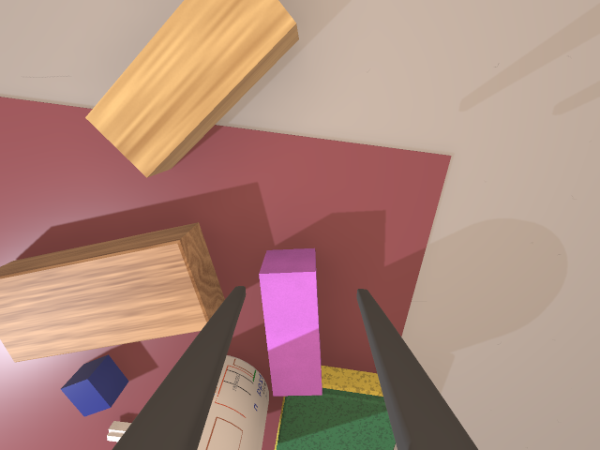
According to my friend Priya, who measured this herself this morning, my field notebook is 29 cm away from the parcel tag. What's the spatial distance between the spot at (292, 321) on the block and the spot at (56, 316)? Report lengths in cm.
12.7
